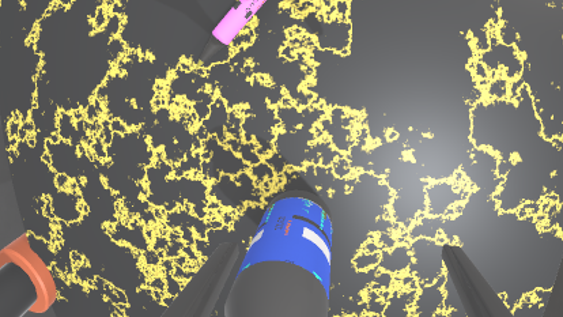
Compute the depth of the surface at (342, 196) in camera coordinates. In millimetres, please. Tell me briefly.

Around 286 millimeters.

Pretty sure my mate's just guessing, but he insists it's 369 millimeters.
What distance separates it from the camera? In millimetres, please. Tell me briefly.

Roughly 286 millimeters.

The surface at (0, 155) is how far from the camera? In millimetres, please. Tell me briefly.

The camera is 501 millimeters from the surface at (0, 155).

